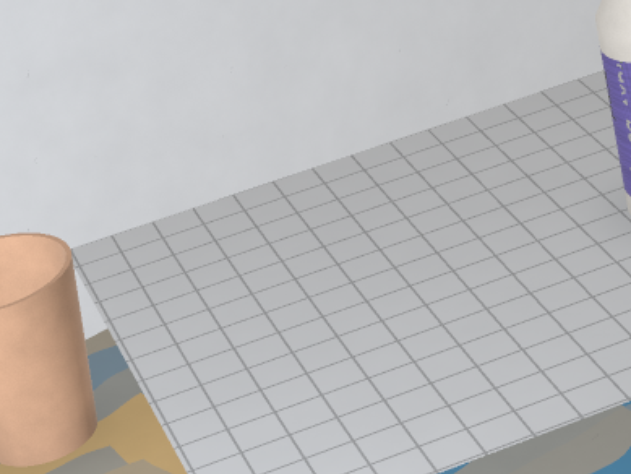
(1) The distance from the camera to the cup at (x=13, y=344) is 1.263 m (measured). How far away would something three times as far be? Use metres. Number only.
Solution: 3.789
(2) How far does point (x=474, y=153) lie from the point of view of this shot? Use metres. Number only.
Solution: 1.528
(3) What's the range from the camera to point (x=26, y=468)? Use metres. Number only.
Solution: 1.307
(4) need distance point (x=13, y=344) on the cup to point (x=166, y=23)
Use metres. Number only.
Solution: 0.537
